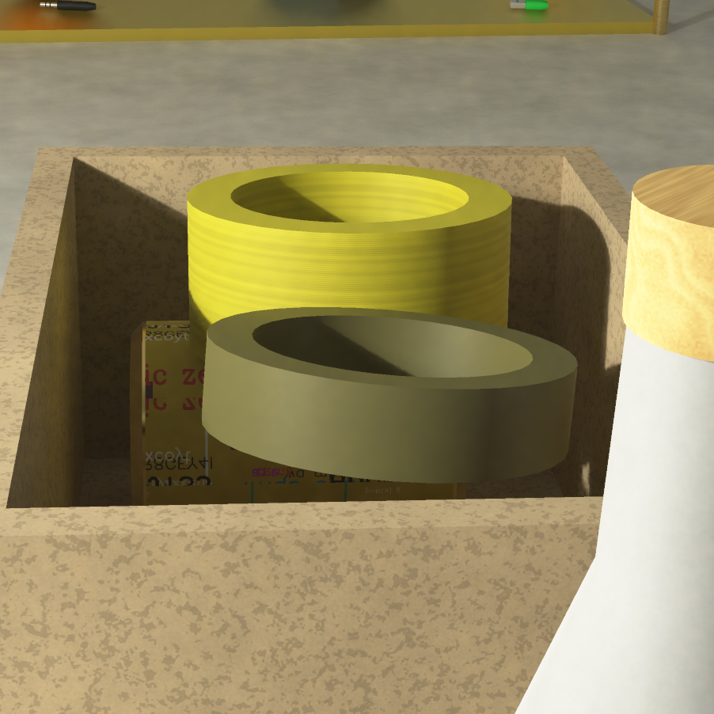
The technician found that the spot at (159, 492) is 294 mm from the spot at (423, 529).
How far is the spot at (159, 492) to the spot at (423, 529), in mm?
294 mm

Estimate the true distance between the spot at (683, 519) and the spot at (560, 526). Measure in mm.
211 mm

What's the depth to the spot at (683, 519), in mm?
315 mm

